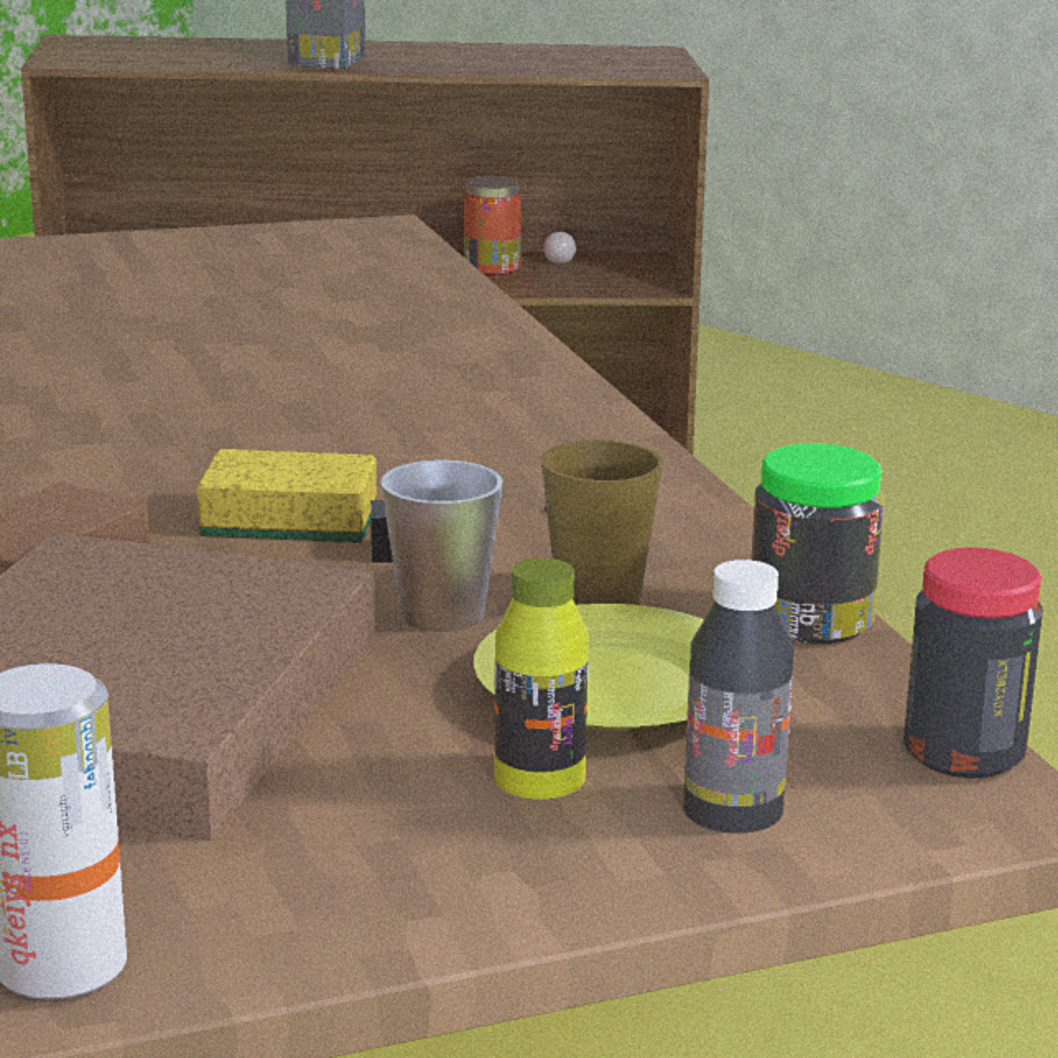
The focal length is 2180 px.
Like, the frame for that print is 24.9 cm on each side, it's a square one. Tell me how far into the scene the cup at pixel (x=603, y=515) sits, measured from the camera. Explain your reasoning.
True size ≈ 10.1 cm
Edges: (602, 440), (602, 603)
Size in pixels = 603 − 440 = 163 px
Distance = focal length × true size / size in pixels = 2180 × 10.1 / 163 = 135.1 cm
